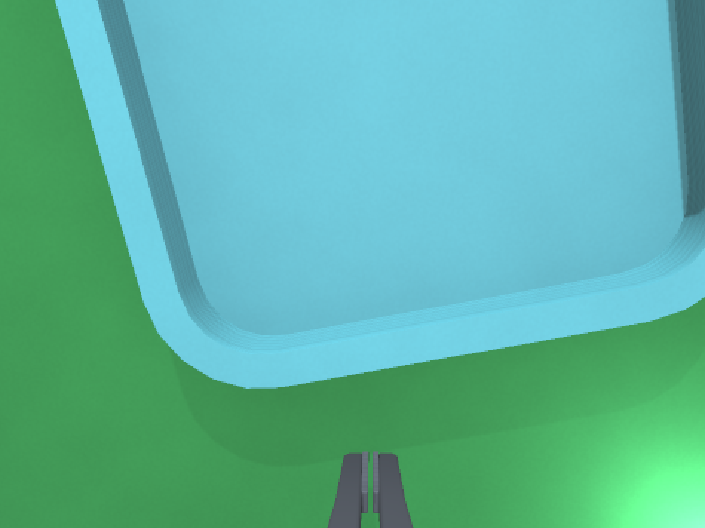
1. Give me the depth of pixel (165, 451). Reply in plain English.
Roughly 0.138 meters.
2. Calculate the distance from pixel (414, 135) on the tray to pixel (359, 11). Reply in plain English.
Around 0.026 meters.
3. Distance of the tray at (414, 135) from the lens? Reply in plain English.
It's 0.119 meters away.
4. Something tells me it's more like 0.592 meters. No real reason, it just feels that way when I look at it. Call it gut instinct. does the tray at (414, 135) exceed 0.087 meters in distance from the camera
Yes
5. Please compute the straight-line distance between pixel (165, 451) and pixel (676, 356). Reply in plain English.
approx 0.119 meters
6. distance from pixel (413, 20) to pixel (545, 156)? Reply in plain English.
About 0.037 meters apart.
